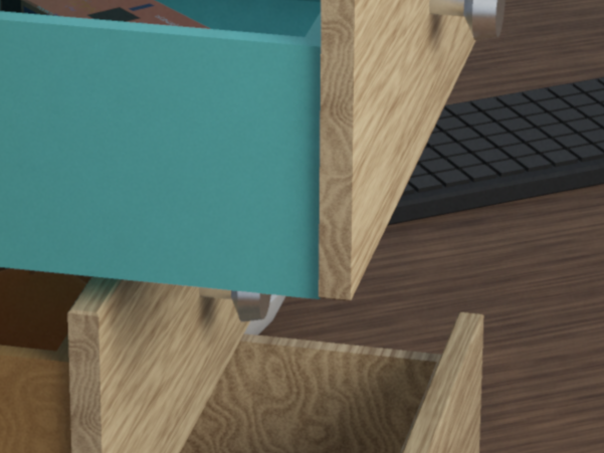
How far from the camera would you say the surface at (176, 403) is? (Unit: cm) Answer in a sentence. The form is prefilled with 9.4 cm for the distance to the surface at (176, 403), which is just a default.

Along the camera's viewing axis, the surface at (176, 403) is 131.3 cm out.

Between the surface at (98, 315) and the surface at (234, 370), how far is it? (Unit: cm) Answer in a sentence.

A straight line from the surface at (234, 370) to the surface at (98, 315) would be 34.7 cm long.

